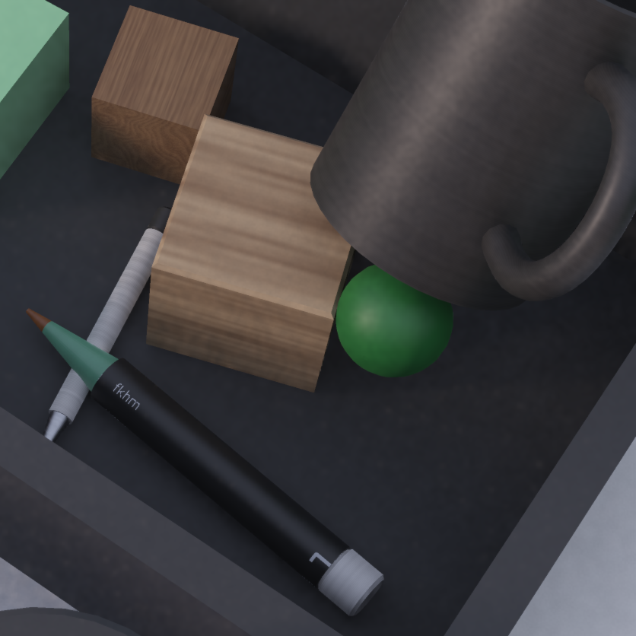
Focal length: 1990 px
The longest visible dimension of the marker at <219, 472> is 13.1 centimetres.
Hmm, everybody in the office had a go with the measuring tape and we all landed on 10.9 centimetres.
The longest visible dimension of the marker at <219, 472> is 10.9 centimetres.
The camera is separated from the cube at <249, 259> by 45.2 centimetres.
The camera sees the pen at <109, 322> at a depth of 48.4 centimetres.
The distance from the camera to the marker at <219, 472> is 46.2 centimetres.
